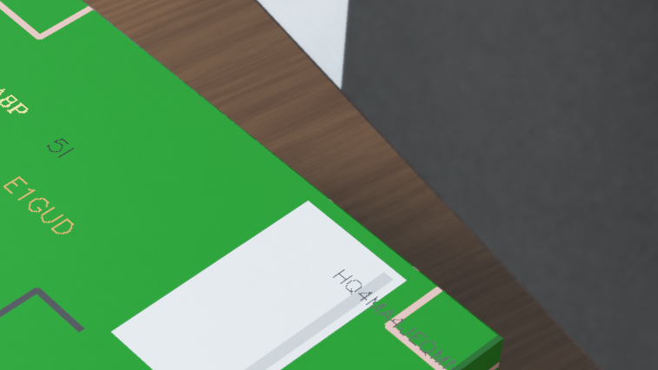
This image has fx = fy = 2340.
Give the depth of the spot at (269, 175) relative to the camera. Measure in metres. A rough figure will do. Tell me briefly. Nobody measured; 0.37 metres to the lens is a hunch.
The spot at (269, 175) has a depth from the camera of 0.45 metres.

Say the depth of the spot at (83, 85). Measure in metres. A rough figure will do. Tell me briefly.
Along the camera's viewing axis, the spot at (83, 85) is 0.46 metres out.

